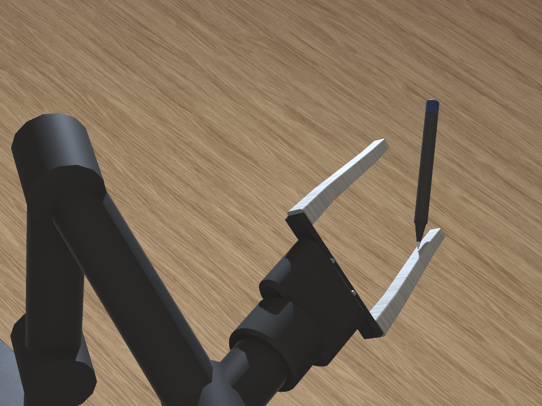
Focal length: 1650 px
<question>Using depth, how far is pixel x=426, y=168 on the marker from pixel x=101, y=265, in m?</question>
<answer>About 0.33 meters</answer>
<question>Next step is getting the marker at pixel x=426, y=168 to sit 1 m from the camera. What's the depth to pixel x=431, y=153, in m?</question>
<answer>About 1.46 meters</answer>
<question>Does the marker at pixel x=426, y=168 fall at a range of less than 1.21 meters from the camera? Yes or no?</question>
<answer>No</answer>
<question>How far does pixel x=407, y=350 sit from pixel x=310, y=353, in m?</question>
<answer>About 1.8 meters</answer>
